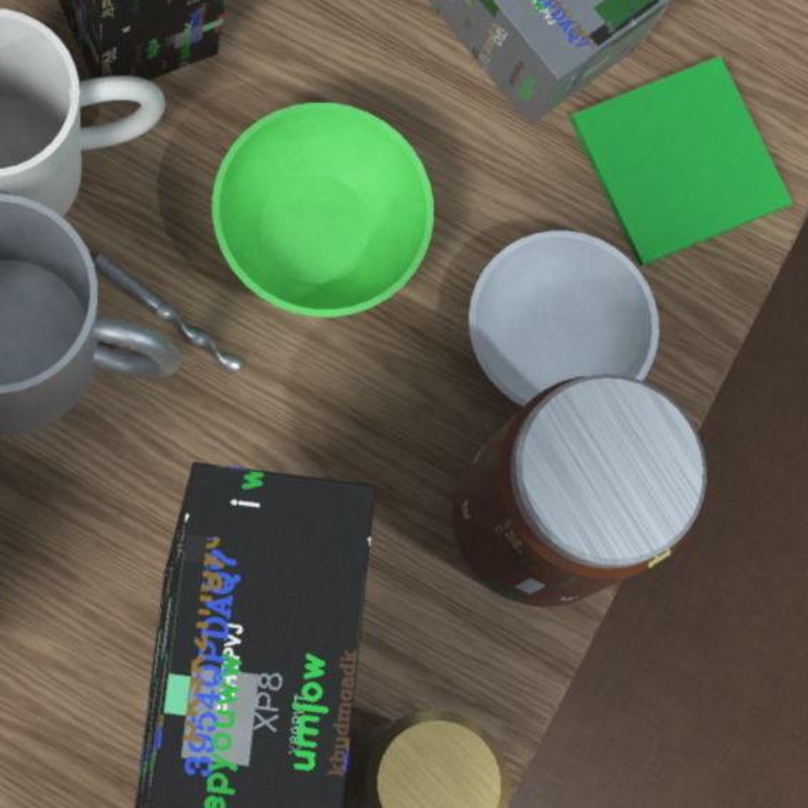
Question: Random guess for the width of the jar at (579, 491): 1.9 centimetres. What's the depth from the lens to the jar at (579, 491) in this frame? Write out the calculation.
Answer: Actual span ≈ 7.7 cm
Edge pixels: (509, 420), (651, 567)
Apparent span = √((651 − 509)² + (567 − 420)²) = 204 px
Focal length ≈ 2190 px
Depth = focal length × actual span / apparent span = 2190 × 7.7 / 204 = 82.7 cm
